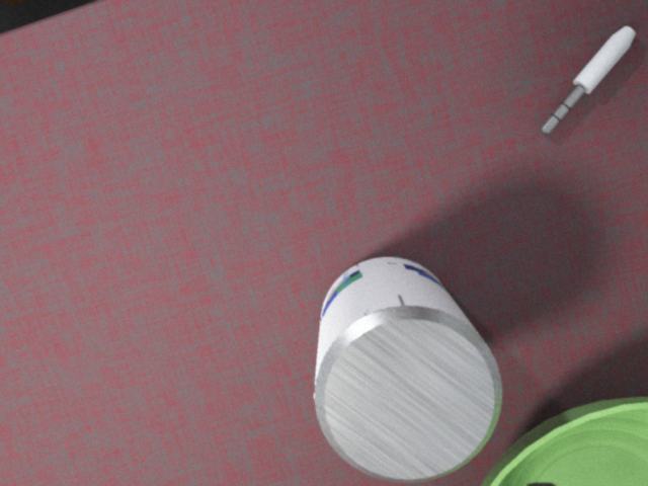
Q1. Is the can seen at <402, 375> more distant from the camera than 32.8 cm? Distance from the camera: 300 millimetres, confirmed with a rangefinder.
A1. no

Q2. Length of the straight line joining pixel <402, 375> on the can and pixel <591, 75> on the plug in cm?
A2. 24.3 cm

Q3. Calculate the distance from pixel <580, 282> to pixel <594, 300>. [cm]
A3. 1.7 cm

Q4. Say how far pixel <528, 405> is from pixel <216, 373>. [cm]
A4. 23.3 cm

